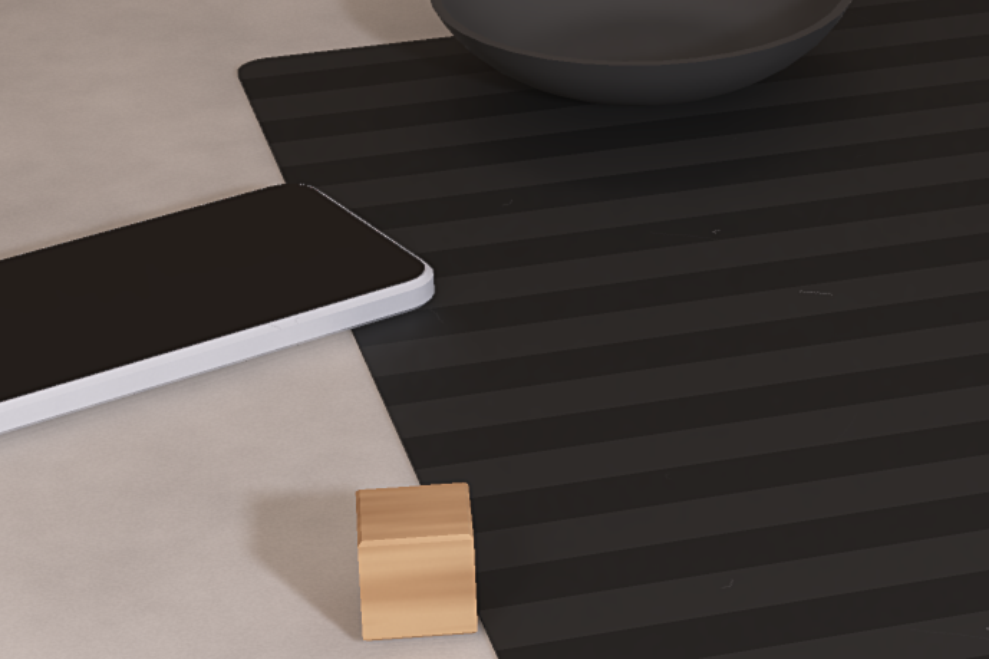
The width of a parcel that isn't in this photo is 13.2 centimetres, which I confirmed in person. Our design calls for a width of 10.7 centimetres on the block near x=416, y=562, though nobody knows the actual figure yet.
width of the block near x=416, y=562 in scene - 2.4 centimetres
